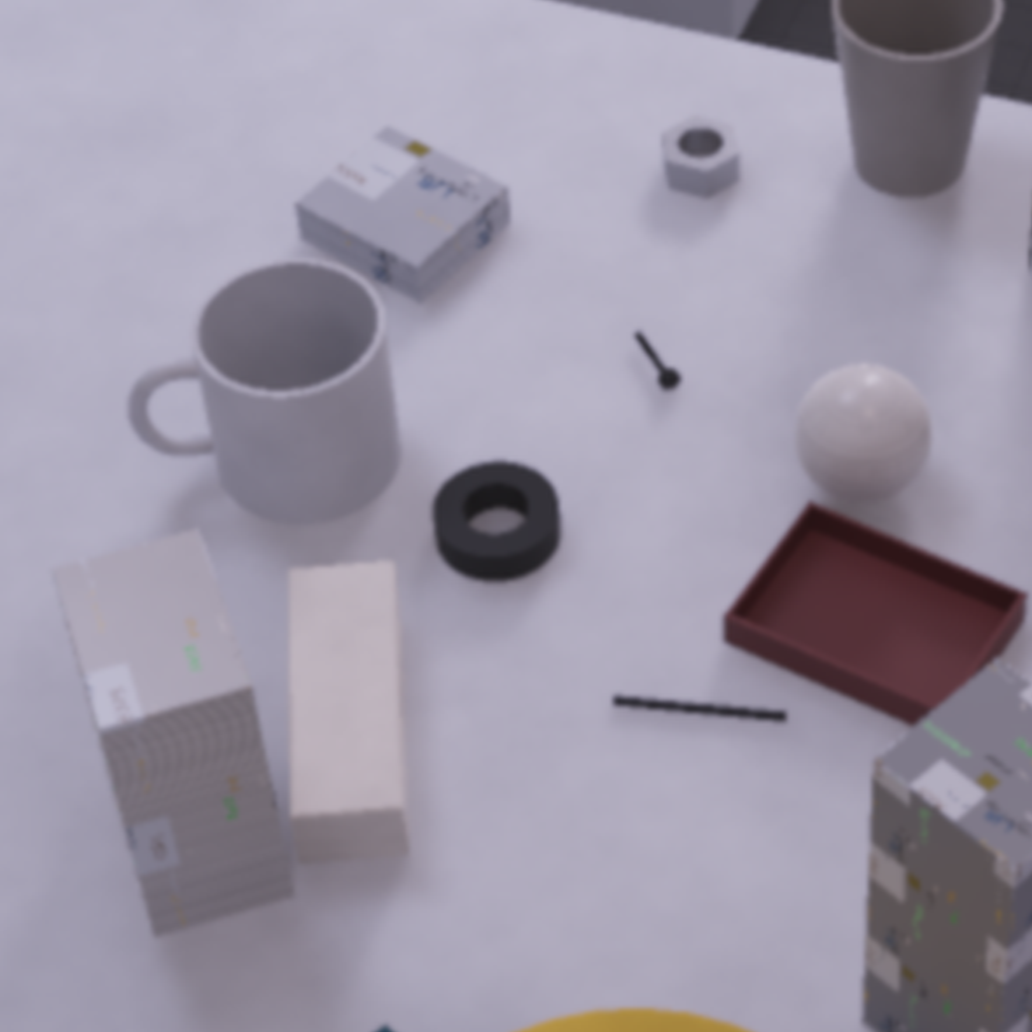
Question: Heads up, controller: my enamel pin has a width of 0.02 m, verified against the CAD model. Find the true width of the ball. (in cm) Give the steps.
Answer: Depth ≈ 148.0 cm
Endpoints: (814, 481), (910, 385)
Size in pixels = √((910 − 814)² + (481 − 385)²) = 136 px
Focal length ≈ 3130 px
True size = depth × size in pixels ÷ focal length = 148.0 × 136 ÷ 3130 = 6.4 cm
